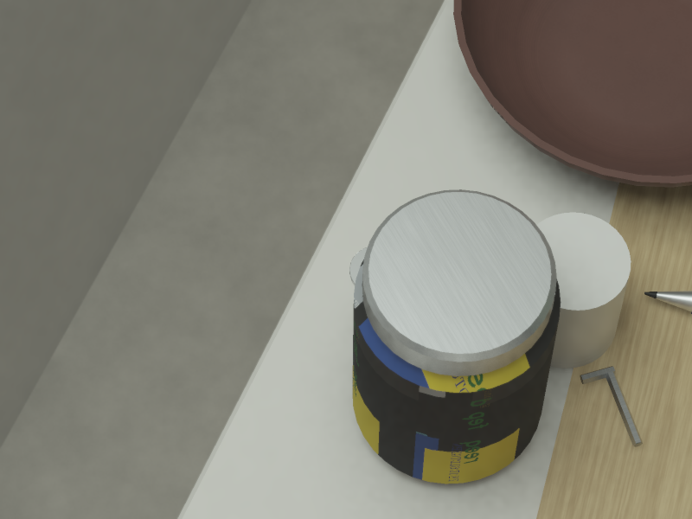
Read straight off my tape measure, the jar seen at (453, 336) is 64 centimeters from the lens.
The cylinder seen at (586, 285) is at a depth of 69.8 centimeters.
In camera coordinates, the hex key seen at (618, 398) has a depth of 72.2 centimeters.
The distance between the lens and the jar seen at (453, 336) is 64 centimeters.
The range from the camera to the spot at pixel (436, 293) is 64.6 centimeters.
